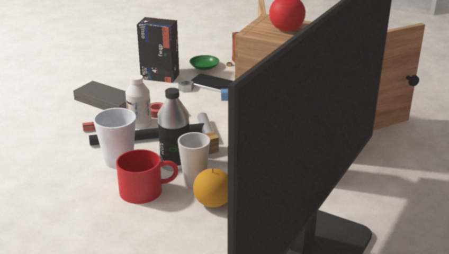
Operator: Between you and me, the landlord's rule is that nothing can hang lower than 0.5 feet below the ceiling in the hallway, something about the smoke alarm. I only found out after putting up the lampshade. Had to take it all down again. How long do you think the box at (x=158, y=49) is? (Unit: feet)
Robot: ~0.6 feet
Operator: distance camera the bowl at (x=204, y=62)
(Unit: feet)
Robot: ~6 feet
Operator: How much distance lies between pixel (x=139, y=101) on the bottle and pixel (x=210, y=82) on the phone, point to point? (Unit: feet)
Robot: ~1 foot
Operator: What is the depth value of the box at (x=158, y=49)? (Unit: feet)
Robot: ~5.5 feet
